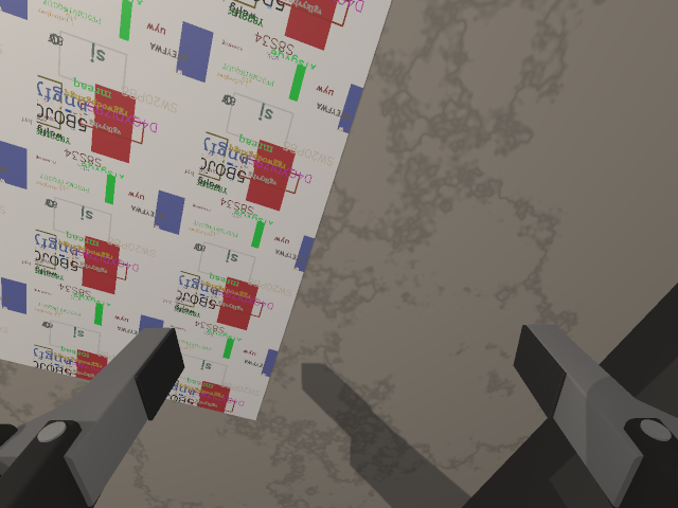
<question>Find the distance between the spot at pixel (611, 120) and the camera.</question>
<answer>approximately 12.7 cm</answer>
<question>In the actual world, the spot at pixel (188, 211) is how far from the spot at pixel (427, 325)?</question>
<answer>approximately 11.6 cm</answer>
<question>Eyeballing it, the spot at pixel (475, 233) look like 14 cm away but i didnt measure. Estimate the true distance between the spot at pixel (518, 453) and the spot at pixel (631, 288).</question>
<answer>approximately 42.1 cm</answer>
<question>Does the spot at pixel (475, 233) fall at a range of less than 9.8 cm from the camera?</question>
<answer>no</answer>
